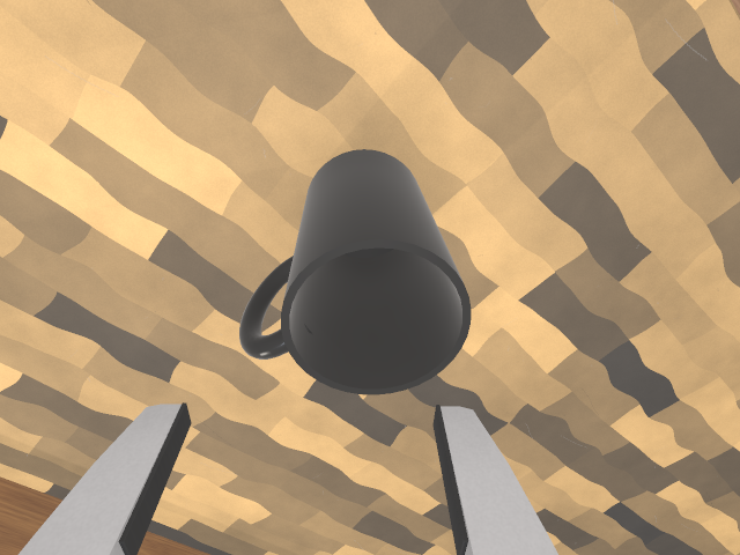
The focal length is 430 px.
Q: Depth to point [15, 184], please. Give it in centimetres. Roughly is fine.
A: 23
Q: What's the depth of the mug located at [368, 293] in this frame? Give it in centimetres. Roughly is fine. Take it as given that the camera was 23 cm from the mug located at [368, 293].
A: 23
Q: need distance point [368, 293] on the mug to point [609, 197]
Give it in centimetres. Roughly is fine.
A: 16
